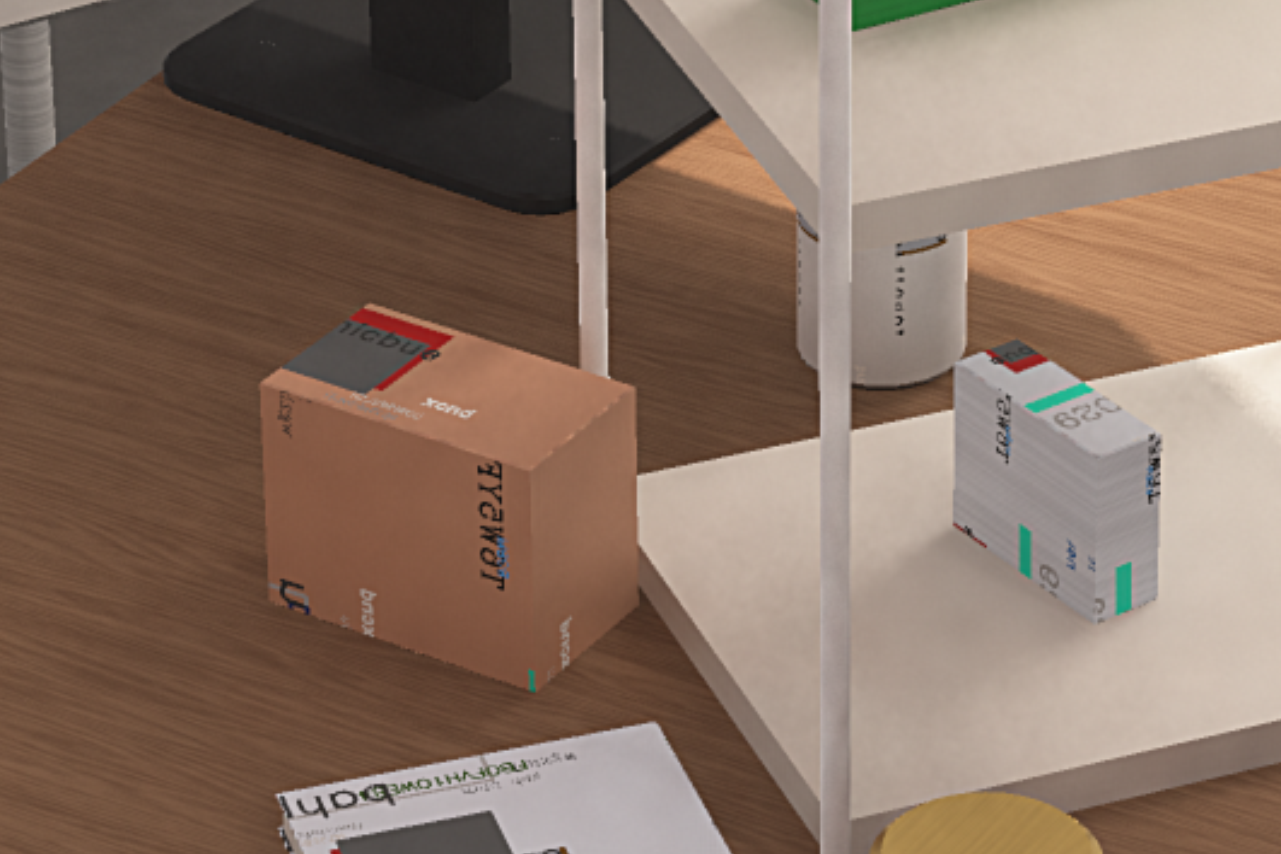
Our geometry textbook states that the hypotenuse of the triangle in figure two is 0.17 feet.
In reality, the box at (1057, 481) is 0.3 feet wide.
